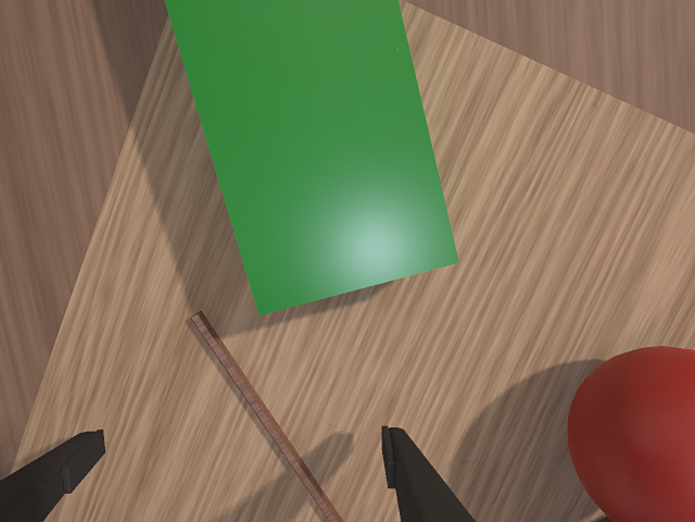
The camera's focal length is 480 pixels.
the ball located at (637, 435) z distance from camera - 92 millimetres
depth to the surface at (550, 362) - 124 millimetres
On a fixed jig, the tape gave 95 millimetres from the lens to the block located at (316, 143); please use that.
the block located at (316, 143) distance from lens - 95 millimetres
